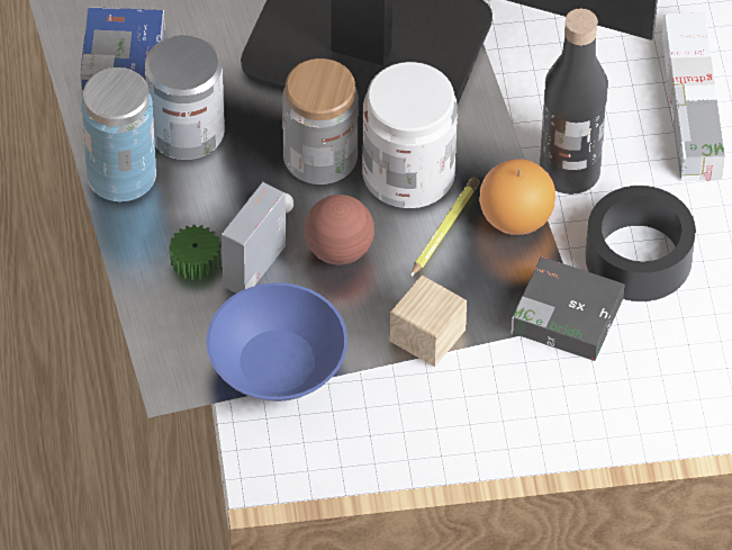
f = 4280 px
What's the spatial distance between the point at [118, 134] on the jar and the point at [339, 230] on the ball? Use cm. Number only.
23
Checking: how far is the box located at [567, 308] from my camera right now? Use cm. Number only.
403
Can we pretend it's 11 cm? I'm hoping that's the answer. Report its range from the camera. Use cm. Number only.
403
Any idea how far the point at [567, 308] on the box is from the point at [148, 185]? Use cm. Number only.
43
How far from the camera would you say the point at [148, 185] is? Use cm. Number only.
412
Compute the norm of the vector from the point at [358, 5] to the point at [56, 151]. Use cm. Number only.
117
